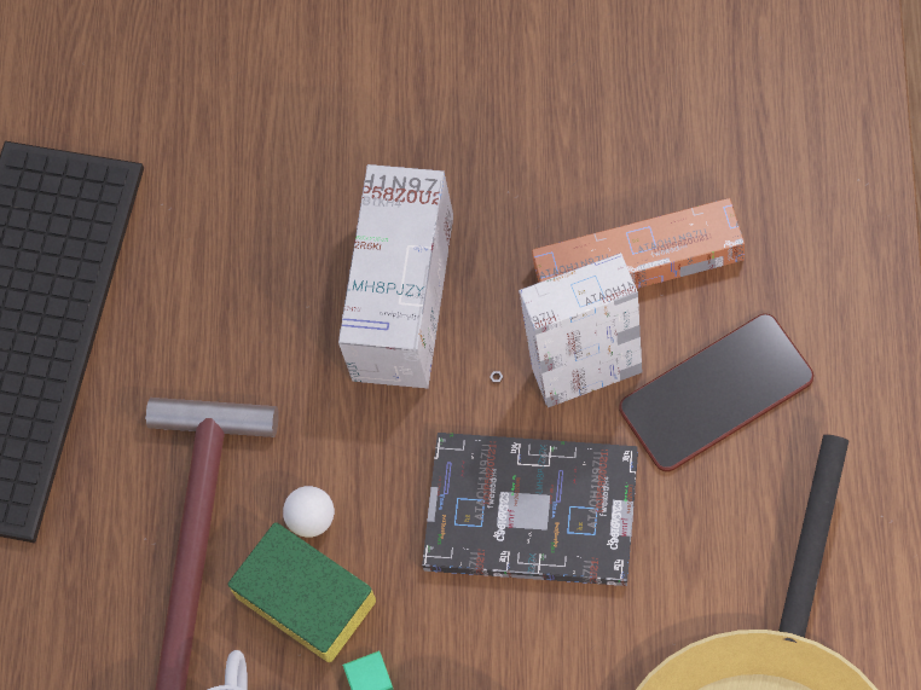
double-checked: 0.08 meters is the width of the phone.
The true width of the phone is 0.08 meters.
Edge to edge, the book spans 0.13 meters.
